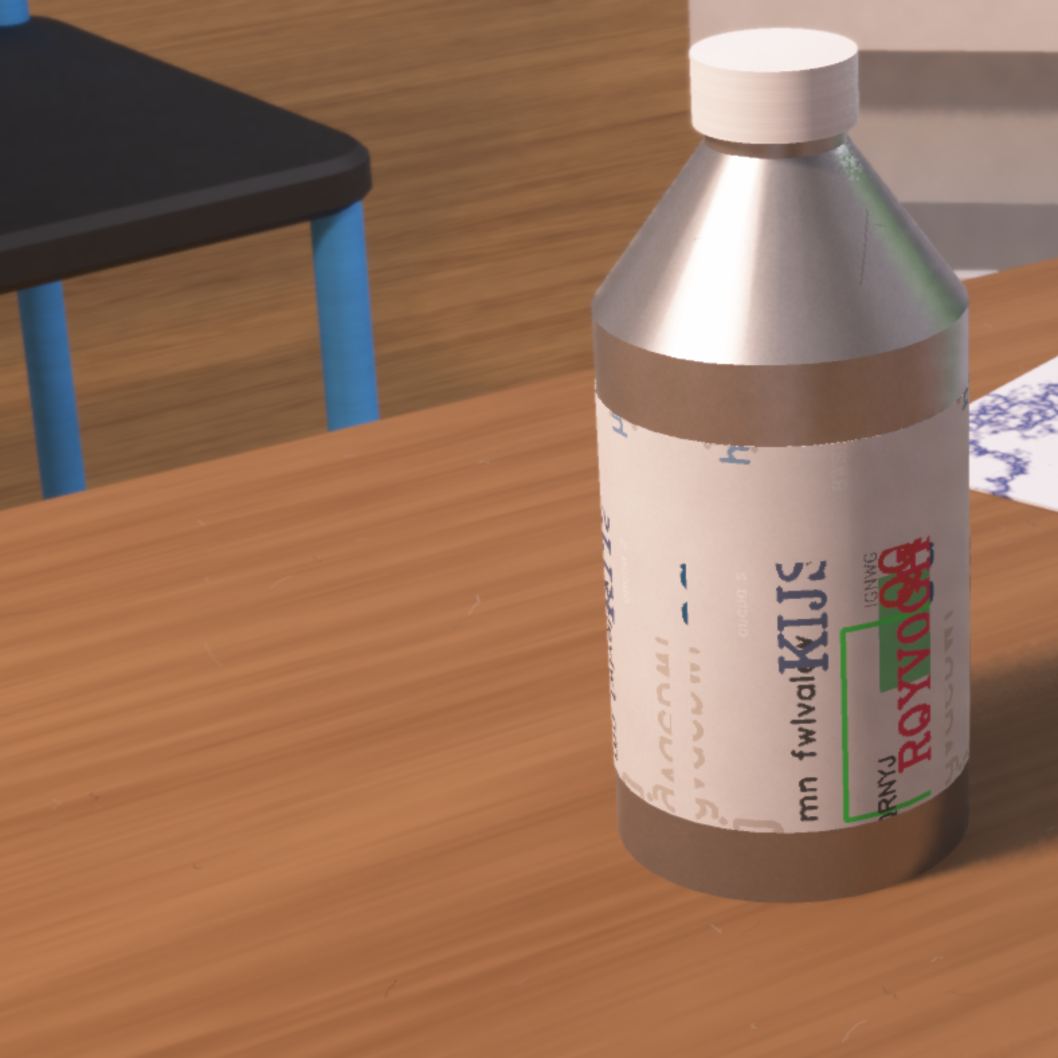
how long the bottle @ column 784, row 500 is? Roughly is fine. 0.16 meters
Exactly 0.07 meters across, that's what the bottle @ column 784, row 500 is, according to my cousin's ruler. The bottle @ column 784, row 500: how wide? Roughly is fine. 0.07 meters
